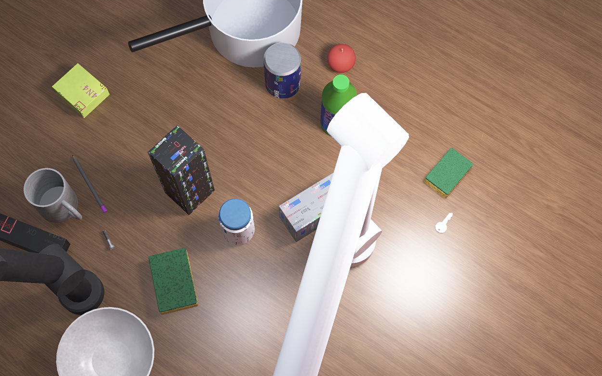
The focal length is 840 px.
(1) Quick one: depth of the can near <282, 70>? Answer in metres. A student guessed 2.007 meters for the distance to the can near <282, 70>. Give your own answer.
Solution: 1.632
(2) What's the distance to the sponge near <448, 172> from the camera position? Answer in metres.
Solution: 1.649
